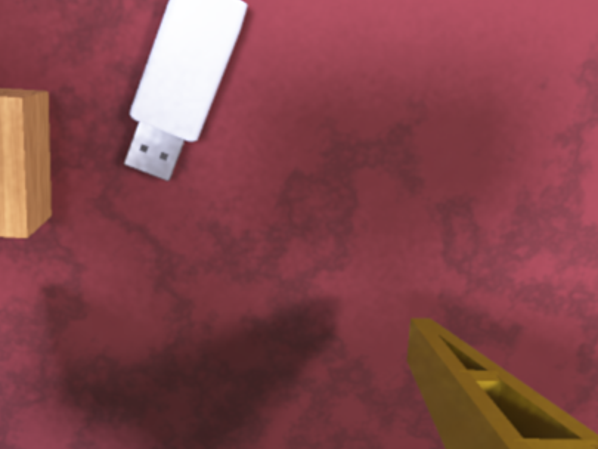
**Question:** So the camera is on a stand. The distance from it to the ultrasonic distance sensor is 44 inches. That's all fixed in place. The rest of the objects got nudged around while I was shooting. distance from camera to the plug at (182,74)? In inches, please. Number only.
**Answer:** 4.7

